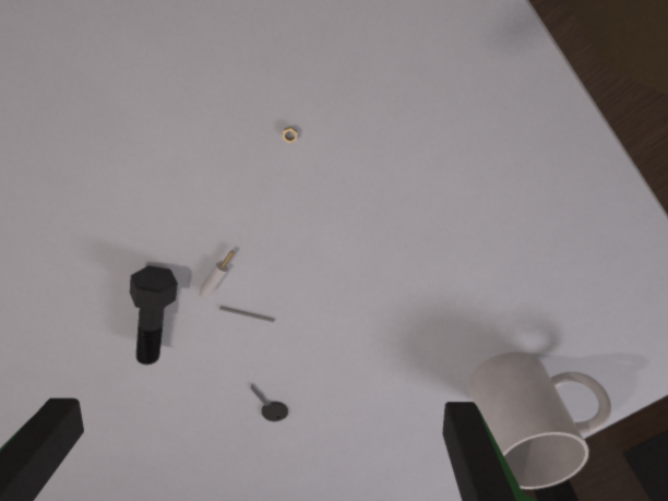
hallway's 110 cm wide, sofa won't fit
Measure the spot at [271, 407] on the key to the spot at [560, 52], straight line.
They're about 39.8 cm apart.
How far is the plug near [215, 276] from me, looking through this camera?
Roughly 39.7 cm.
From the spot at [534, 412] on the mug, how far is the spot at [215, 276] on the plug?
Close to 28.8 cm.
